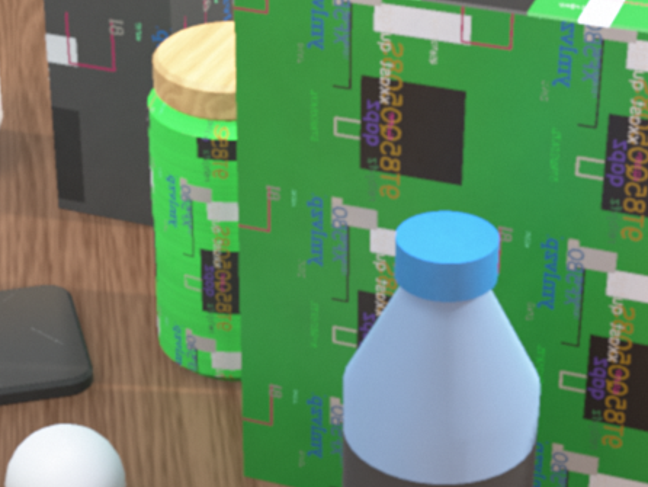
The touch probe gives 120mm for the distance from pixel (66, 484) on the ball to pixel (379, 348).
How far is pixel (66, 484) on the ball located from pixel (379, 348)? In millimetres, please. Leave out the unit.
120

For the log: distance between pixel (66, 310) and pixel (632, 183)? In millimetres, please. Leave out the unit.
222

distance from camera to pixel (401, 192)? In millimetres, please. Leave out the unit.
526

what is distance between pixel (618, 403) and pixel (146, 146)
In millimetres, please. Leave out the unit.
226

